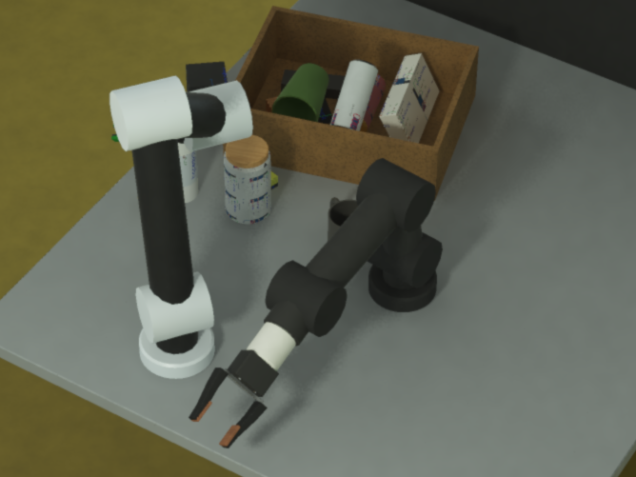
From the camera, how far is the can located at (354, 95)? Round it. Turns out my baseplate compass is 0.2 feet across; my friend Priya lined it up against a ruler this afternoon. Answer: I'd say 13 feet.
